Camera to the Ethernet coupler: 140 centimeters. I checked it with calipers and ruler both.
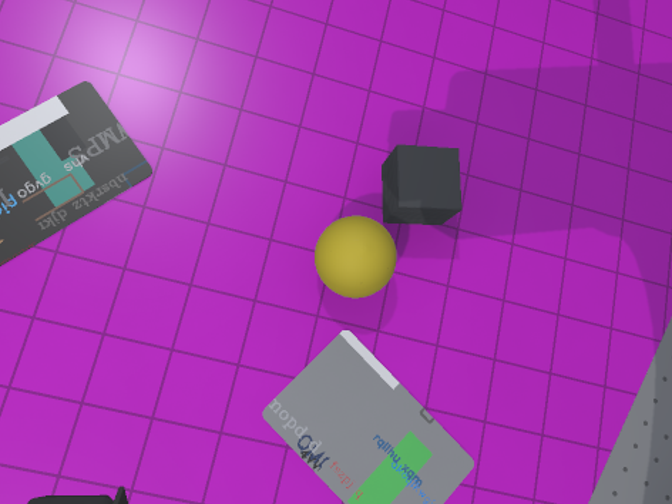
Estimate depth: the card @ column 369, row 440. approximately 29.3 centimeters
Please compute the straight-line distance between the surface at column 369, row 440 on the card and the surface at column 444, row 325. approximately 6.4 centimeters
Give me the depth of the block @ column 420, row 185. approximately 29.1 centimeters
